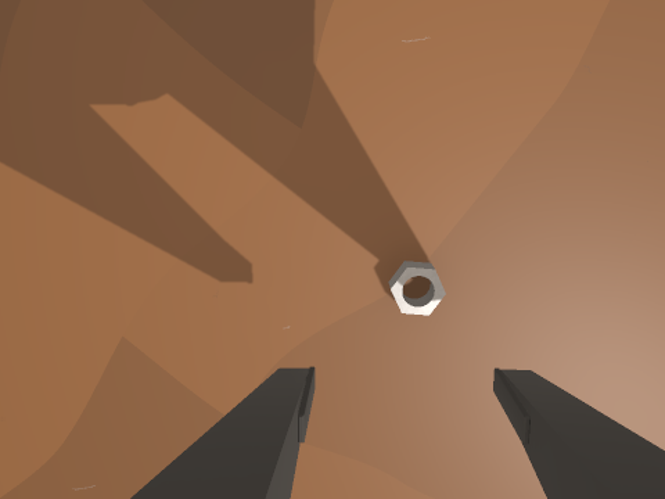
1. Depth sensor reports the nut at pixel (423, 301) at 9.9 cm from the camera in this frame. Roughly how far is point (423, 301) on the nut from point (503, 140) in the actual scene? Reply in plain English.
Straight line: 3.4 cm.
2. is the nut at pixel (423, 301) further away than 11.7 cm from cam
Nope.
